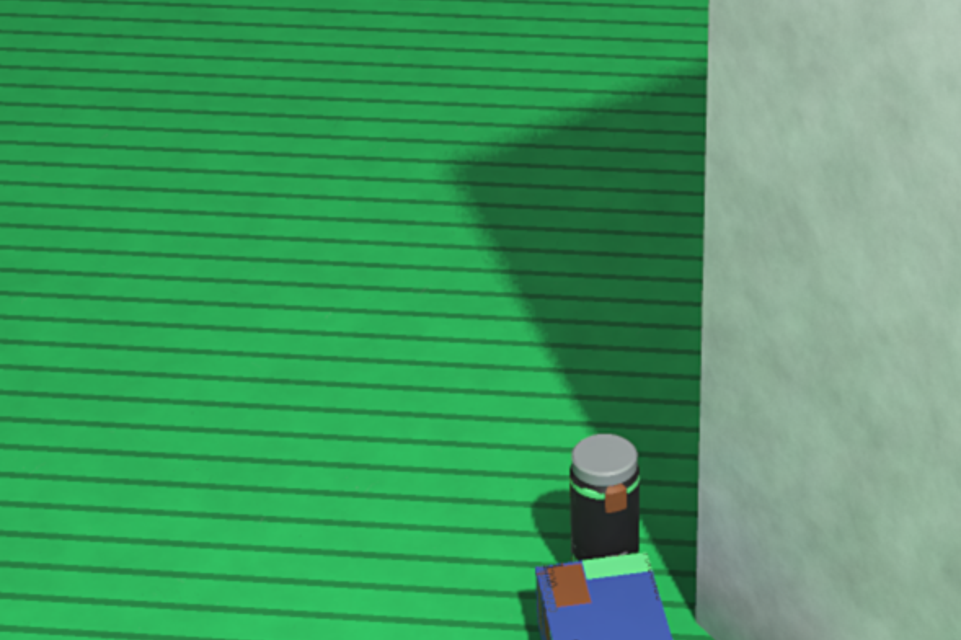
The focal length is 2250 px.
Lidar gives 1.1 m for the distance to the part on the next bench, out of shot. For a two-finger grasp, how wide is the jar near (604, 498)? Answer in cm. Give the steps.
Depth ≈ 191.4 cm
Edge pixels: (570, 497), (638, 497)
Apparent size = 638 - 570 = 68 px
True size = depth * apparent size / focal length = 191.4 * 68 / 2250 = 5.8 cm
